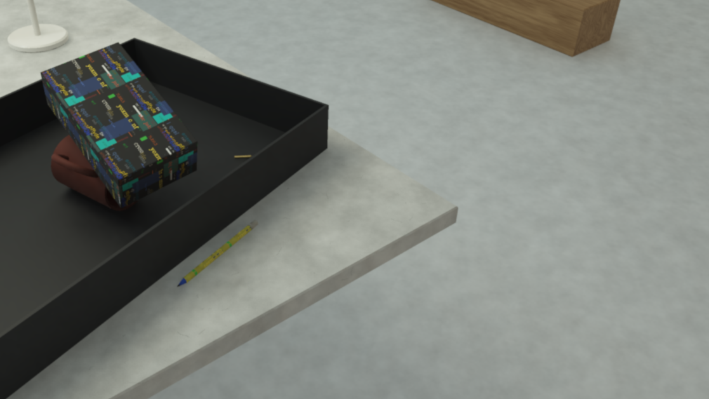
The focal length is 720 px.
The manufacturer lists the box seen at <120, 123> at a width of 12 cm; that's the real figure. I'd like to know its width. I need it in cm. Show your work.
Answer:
Actual span = 12.0 cm (as stated)
So the width is 12.0 cm.
